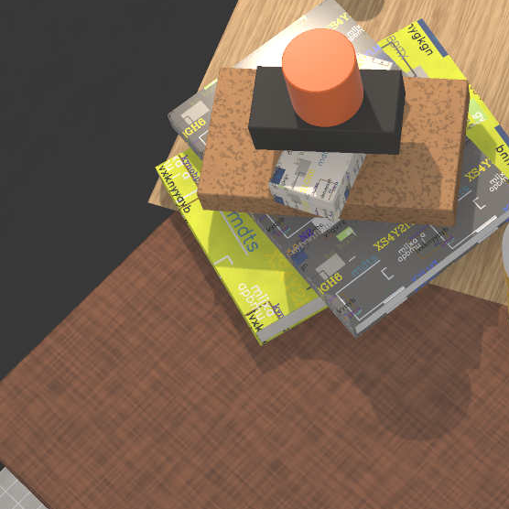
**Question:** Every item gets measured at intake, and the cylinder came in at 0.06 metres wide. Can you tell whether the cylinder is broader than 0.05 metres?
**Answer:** yes

